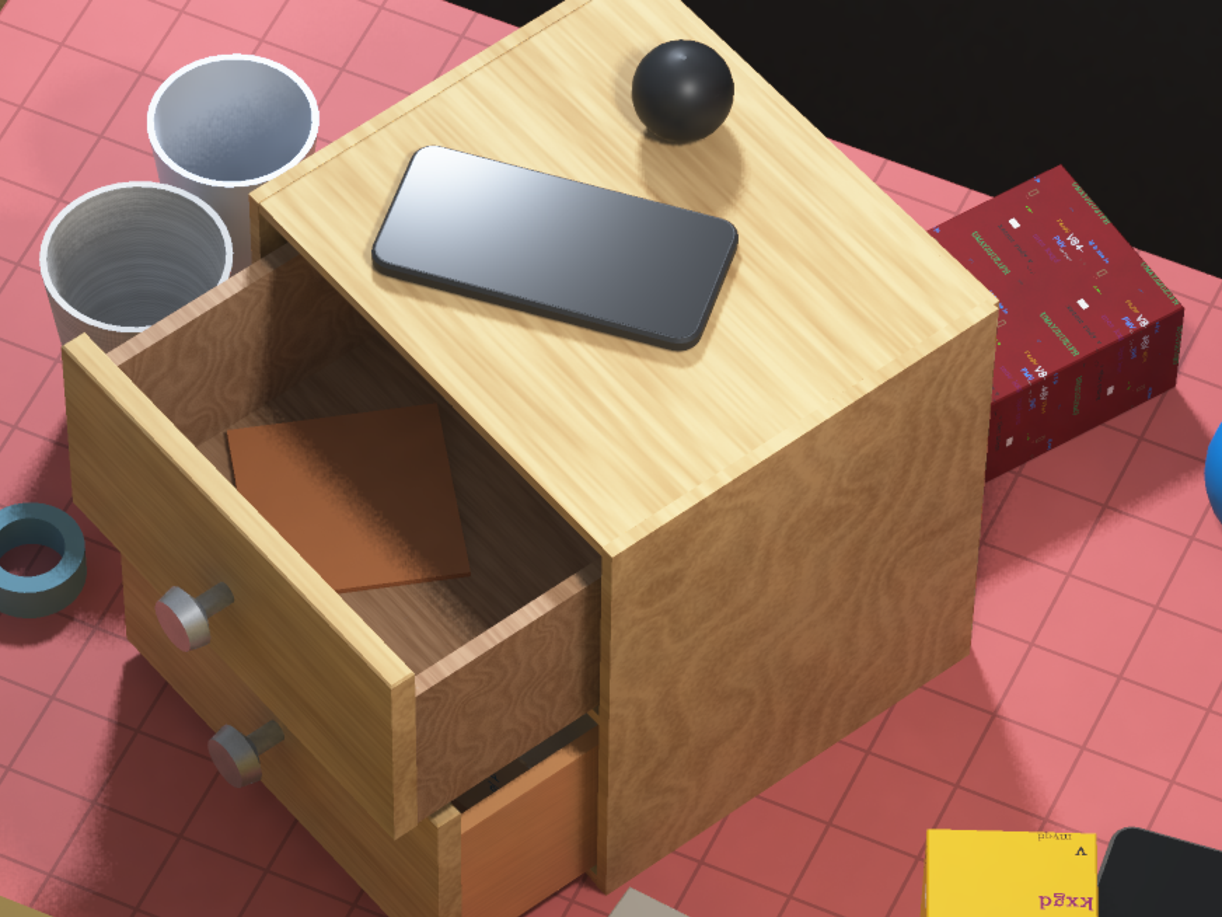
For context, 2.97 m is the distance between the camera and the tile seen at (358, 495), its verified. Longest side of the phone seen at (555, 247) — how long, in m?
0.13 m end to end.
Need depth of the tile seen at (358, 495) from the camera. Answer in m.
That's 2.97 m.
